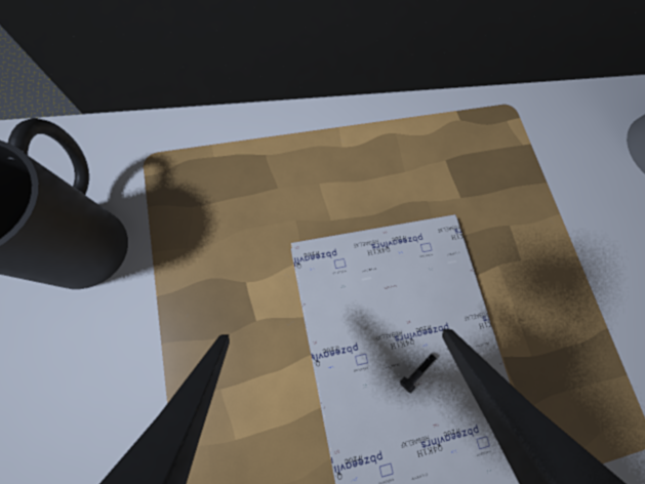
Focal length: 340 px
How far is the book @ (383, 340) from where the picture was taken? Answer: 264 mm
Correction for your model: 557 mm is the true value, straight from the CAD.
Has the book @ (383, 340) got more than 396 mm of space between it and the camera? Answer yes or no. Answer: yes
